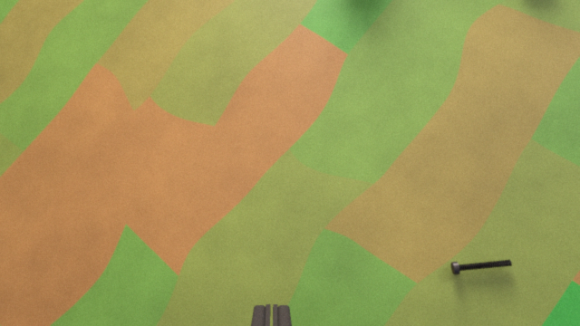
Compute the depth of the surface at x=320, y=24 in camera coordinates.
23.1 centimetres
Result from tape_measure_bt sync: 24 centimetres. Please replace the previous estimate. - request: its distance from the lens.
24 centimetres
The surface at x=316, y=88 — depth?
22.7 centimetres
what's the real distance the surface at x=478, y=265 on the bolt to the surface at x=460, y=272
0.9 centimetres
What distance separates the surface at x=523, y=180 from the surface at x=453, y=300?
6.9 centimetres
